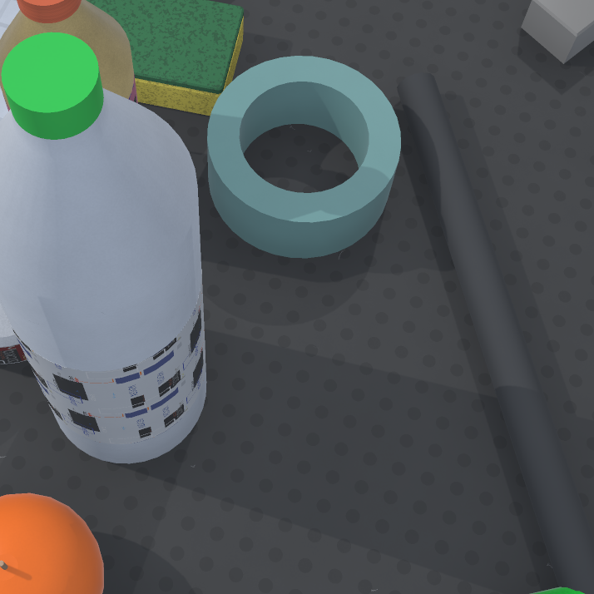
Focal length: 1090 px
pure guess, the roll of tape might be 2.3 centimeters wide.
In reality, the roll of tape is 11 centimeters wide.
